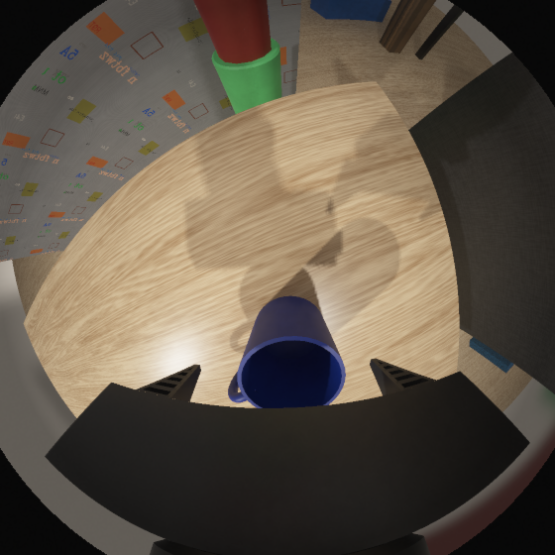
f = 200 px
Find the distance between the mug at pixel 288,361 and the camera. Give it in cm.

21.9 cm

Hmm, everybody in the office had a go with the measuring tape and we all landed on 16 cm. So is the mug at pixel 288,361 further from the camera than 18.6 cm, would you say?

no

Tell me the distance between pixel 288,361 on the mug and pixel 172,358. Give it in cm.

11.6 cm

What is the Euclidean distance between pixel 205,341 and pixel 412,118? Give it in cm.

129.8 cm

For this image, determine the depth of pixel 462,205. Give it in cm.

24.5 cm

